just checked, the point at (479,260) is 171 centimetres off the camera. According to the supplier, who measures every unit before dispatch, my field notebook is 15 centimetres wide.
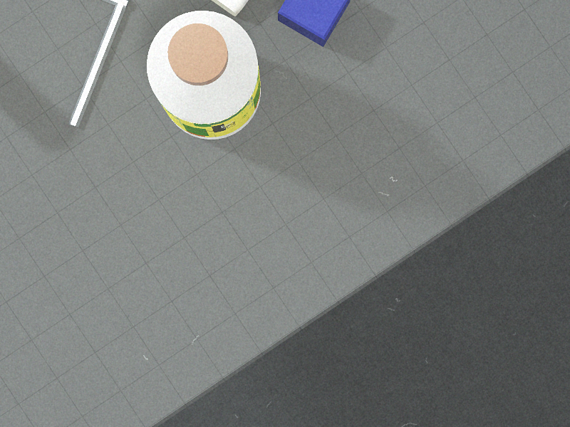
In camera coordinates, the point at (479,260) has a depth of 171 centimetres.
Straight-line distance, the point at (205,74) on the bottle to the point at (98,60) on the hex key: 17 centimetres.
